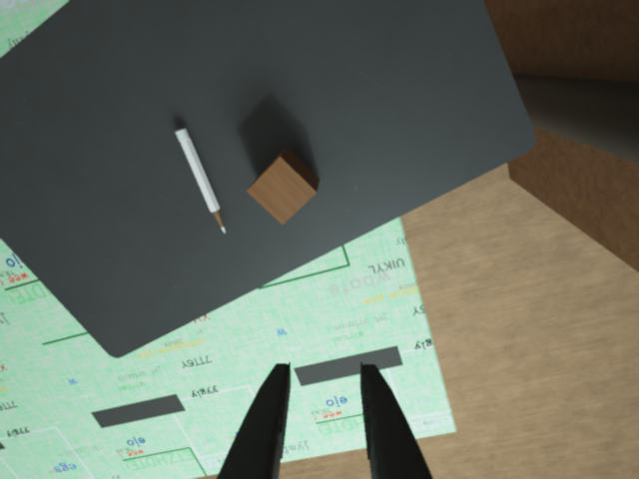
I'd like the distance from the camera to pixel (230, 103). 0.36 m
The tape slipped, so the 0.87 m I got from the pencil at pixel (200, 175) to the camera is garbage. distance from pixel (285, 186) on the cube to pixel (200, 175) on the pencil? 0.09 m
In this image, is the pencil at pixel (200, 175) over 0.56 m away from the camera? No
